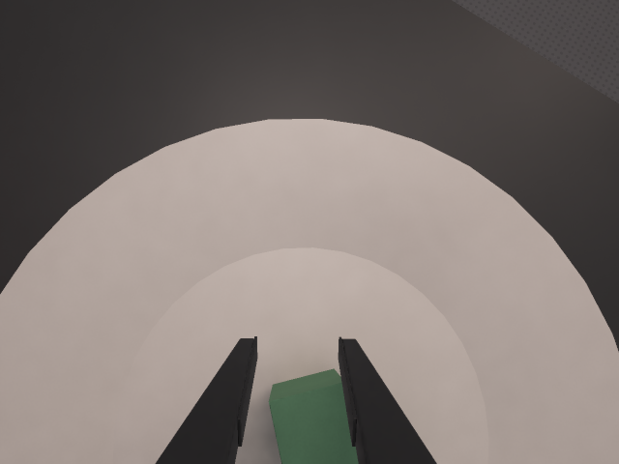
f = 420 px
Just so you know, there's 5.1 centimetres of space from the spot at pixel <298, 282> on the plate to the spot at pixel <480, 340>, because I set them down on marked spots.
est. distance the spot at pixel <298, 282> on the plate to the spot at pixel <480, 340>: 5.1 centimetres
